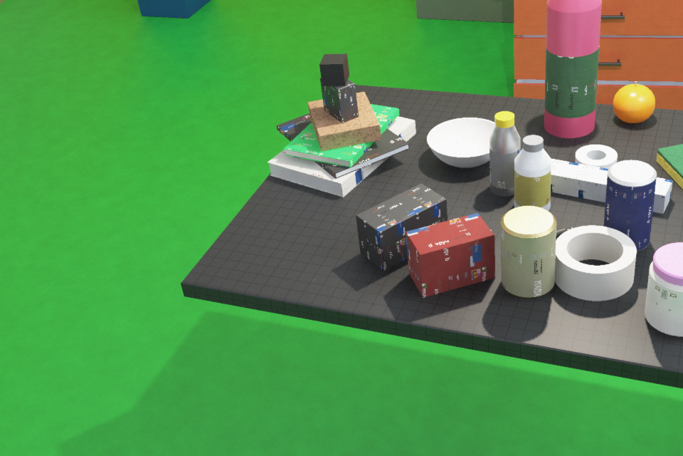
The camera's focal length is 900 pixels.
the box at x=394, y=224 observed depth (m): 1.3
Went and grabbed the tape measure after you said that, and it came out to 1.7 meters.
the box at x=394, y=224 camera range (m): 1.7
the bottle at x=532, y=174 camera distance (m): 1.77
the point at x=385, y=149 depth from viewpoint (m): 2.01
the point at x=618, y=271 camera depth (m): 1.57
